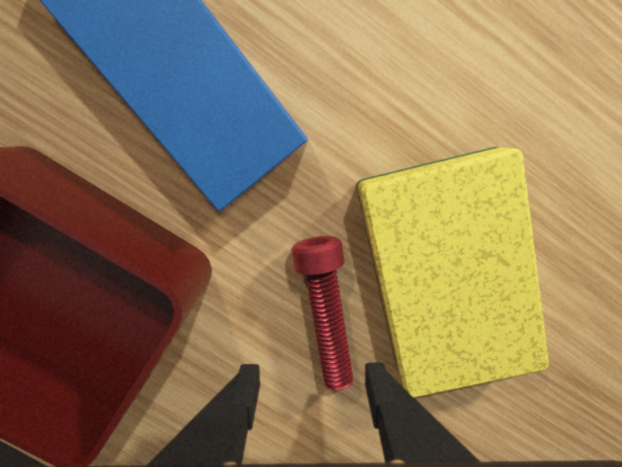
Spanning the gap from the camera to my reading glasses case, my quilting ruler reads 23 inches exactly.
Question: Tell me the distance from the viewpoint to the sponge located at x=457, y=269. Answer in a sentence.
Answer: The sponge located at x=457, y=269 has a depth from the camera of 7.7 inches.

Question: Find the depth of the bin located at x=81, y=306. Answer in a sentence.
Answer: The bin located at x=81, y=306 has a depth from the camera of 8.8 inches.

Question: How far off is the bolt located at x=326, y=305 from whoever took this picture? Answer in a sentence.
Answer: Seen from the camera, the bolt located at x=326, y=305 lies at a depth of 8.1 inches.

